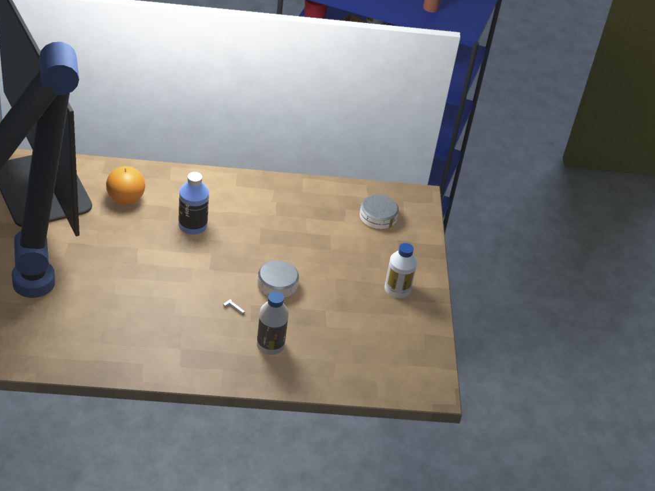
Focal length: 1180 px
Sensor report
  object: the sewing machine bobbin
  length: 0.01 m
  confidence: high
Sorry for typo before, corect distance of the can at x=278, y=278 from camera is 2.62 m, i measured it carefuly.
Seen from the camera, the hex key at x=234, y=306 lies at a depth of 2.59 m.
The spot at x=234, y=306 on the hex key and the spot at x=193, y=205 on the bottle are 0.27 m apart.
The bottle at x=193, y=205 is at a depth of 2.68 m.
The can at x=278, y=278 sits 2.62 m from the camera.
